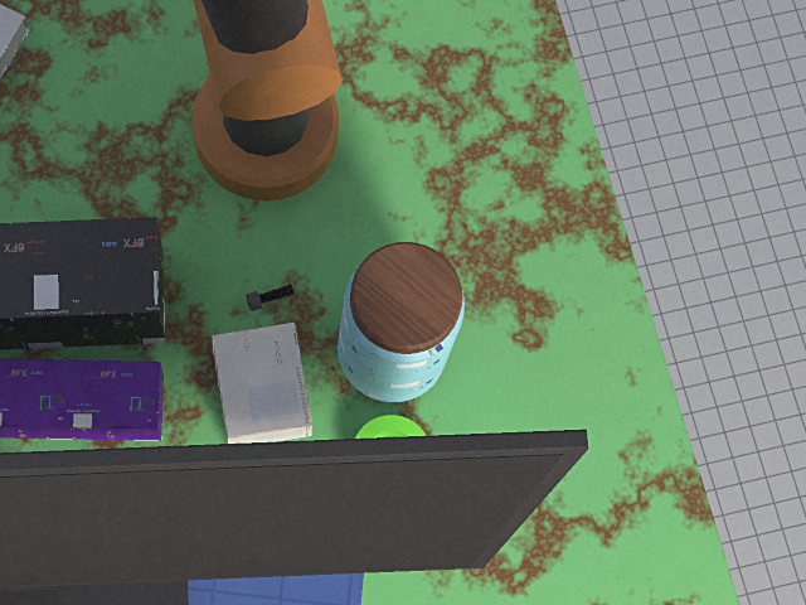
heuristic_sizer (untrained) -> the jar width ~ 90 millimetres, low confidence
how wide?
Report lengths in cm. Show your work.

Distance ~ 106.4 cm
Edge pixels: (344, 306), (455, 337)
Apparent span = sqrt((455 - 344)**2 + (337 - 306)**2) = 115 px
Focal length ~ 1770 px
Physical span = distance * apparent span / focal length = 106.4 * 115 / 1770 = 6.9 cm
